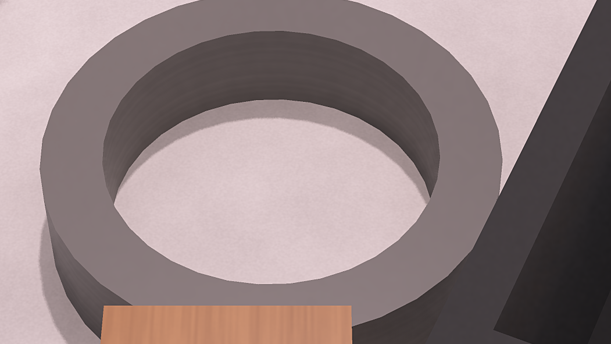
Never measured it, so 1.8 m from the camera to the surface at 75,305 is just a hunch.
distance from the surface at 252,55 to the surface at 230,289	0.077 m.
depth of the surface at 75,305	0.387 m.
